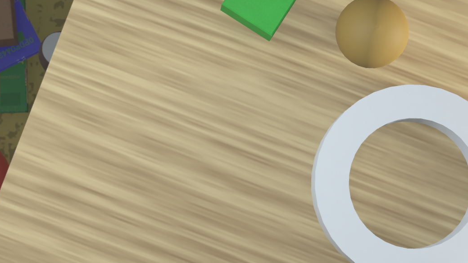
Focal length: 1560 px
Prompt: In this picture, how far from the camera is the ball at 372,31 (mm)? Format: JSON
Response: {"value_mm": 898}

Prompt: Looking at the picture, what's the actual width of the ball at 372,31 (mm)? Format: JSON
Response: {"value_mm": 42}

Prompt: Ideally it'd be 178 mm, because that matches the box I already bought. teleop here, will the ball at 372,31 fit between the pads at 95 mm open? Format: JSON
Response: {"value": true}

